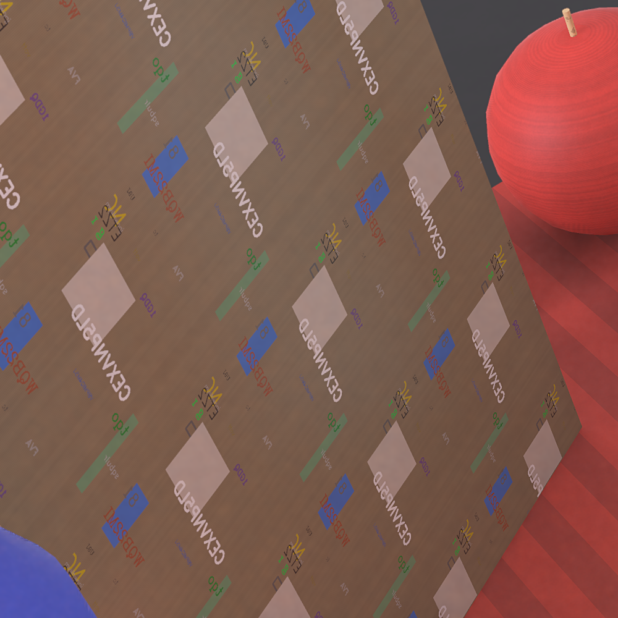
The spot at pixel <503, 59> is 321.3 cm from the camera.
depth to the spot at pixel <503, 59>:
321.3 cm.
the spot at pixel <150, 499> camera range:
60.7 cm.
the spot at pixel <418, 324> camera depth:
71.6 cm.
